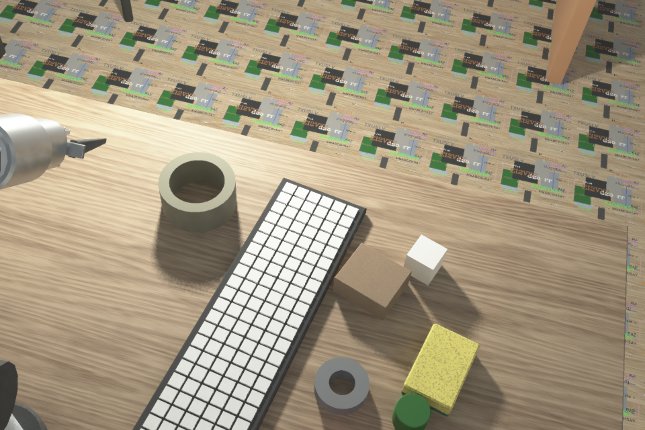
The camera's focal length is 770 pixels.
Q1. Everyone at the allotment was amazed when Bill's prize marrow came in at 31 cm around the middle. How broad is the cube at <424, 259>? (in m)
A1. 0.046 meters

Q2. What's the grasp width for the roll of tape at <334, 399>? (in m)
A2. 0.065 meters

